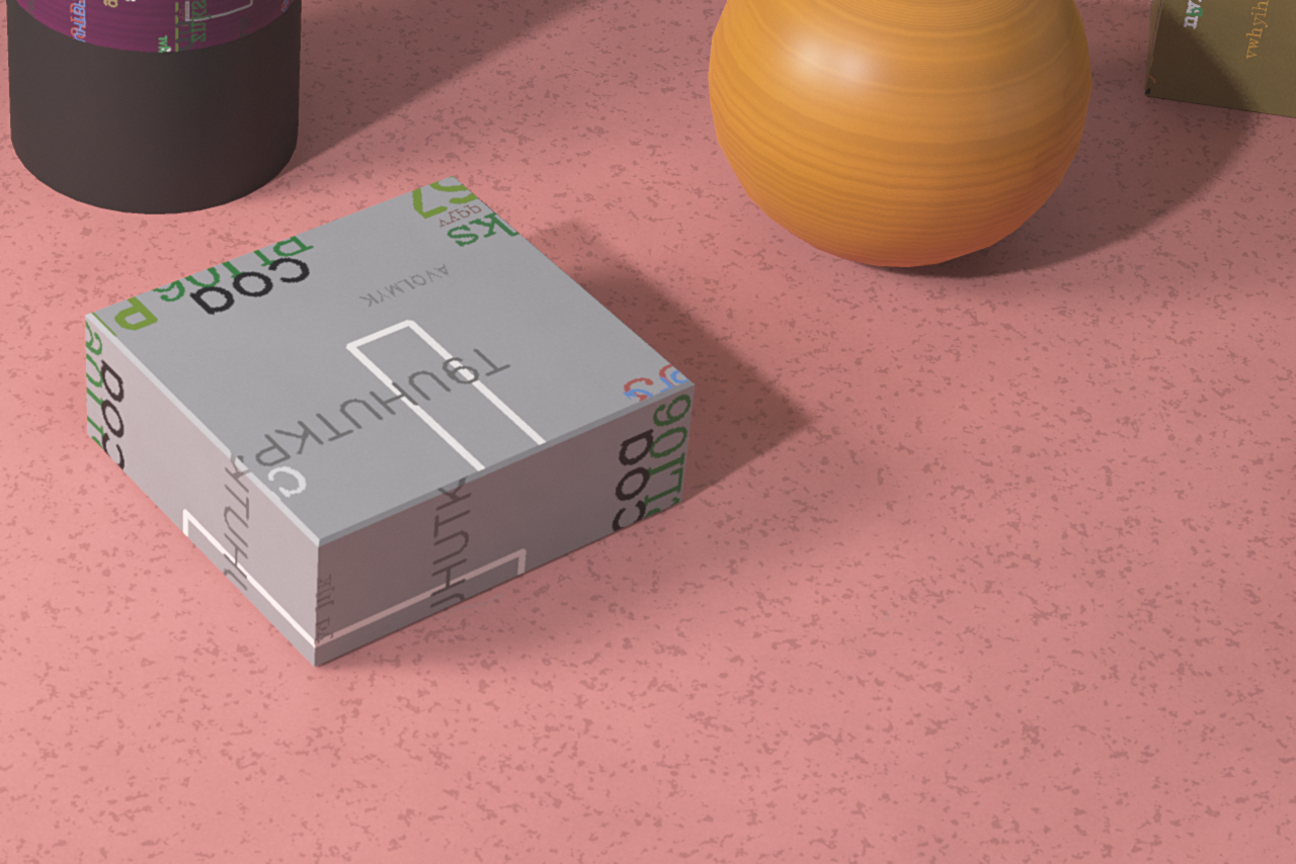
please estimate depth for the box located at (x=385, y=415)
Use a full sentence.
Relative to the camera, the box located at (x=385, y=415) sits at a depth of 68.3cm.

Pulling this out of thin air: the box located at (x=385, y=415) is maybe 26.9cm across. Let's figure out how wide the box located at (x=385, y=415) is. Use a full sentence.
Width-wise, the box located at (x=385, y=415) comes in at 9.1cm.

